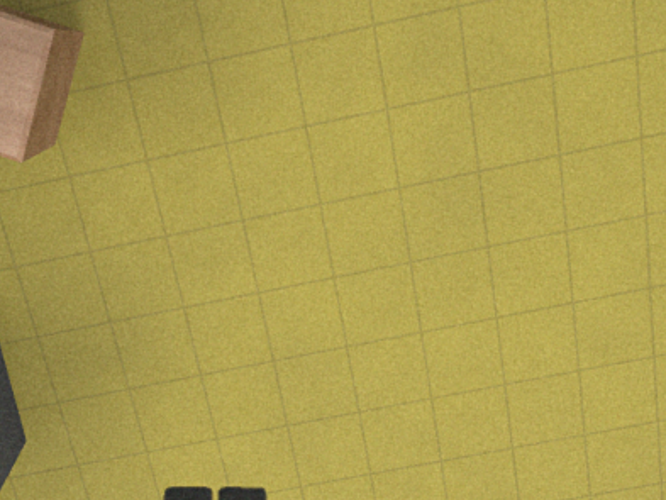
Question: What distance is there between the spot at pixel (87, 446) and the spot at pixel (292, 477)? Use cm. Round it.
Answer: 7 cm

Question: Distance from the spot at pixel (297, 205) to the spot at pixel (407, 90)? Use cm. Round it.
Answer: 5 cm

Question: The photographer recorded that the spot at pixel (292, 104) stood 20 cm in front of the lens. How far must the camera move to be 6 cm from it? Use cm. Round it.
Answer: 14 cm

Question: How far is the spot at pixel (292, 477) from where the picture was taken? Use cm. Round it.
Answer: 24 cm

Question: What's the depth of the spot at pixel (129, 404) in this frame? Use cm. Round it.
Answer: 22 cm

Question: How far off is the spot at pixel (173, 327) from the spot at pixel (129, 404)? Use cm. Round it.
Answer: 3 cm

